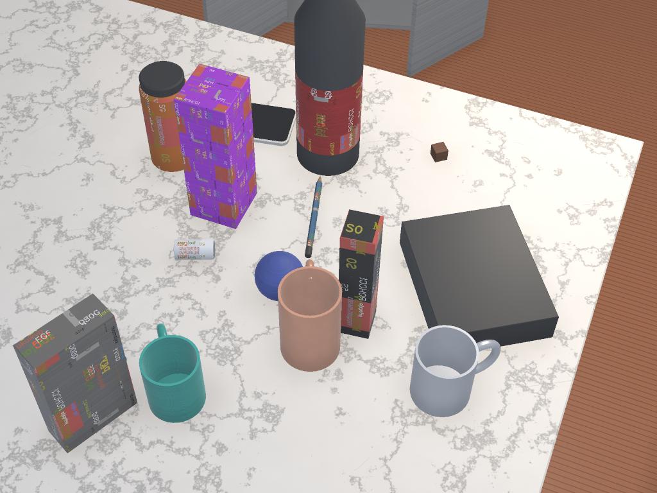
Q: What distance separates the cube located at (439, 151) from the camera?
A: About 54.7 in
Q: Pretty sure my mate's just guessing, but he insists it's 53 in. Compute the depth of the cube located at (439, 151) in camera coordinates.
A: About 54.7 in
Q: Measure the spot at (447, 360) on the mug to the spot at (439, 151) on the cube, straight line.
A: About 13.5 in
